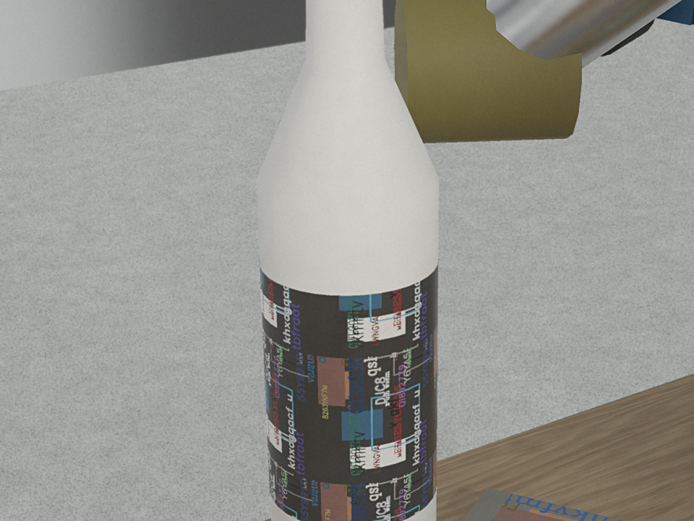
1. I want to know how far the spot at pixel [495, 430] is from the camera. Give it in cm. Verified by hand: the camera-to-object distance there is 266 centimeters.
266
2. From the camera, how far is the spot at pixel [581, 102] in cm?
467.6
